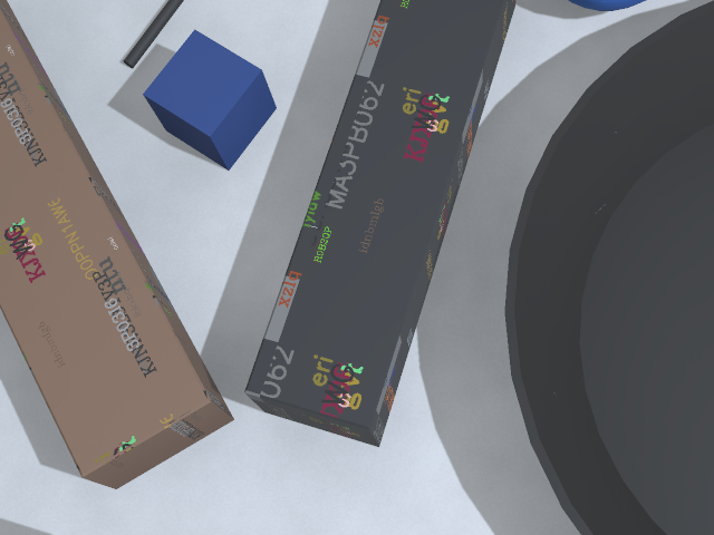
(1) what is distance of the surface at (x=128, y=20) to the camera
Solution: I'd say 43.5 cm.
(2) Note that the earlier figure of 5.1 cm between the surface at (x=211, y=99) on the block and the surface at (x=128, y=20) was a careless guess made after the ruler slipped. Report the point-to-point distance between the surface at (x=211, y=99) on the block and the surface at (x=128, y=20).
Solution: About 7.6 cm.
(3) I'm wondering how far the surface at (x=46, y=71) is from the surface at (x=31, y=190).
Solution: 7.7 cm
